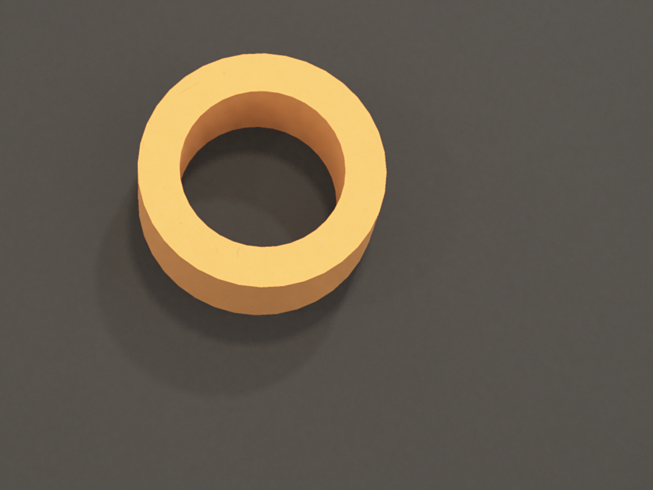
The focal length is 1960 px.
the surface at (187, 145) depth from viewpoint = 383 mm
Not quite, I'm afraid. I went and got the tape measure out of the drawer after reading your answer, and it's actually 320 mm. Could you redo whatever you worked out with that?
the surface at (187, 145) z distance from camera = 320 mm
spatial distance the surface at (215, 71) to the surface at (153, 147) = 17 mm
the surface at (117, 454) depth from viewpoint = 314 mm
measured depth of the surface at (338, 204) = 313 mm
